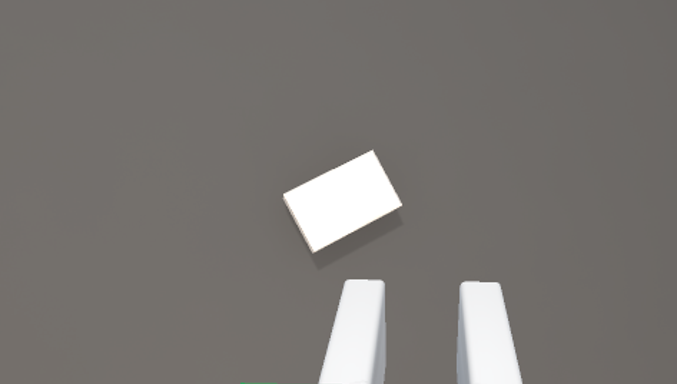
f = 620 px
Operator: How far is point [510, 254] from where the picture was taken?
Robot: 0.225 m
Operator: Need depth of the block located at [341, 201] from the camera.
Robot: 0.21 m
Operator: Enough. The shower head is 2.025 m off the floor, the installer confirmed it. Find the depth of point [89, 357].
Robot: 0.206 m
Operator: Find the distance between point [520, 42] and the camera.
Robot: 0.239 m
